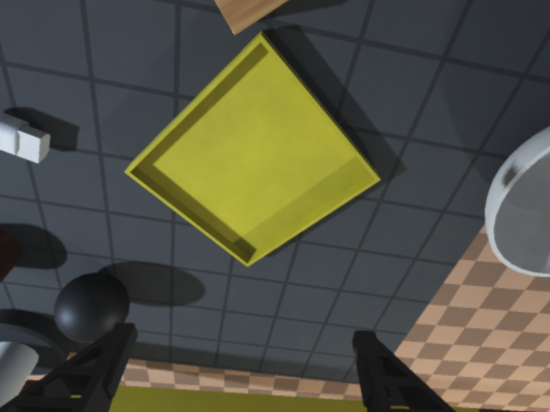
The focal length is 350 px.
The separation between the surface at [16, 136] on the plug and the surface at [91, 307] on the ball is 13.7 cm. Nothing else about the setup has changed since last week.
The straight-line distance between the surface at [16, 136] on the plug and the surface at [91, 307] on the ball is 13.7 cm.
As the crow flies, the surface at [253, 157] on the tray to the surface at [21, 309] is 29.9 cm.
